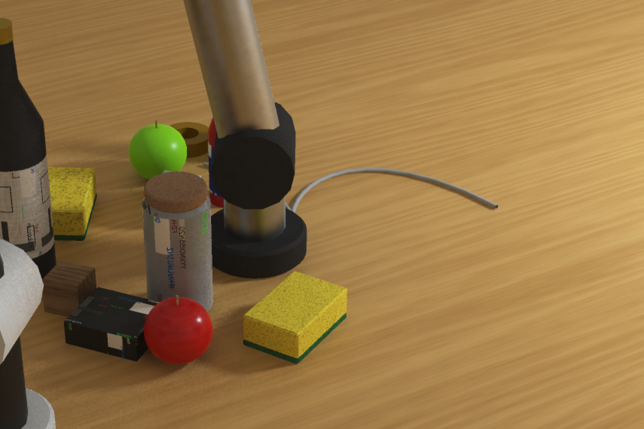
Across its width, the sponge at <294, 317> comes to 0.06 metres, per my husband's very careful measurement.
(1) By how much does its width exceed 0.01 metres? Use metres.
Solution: 0.05 metres.
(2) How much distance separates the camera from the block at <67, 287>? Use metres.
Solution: About 1.24 metres.
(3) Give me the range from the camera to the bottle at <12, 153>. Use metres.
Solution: About 1.23 metres.
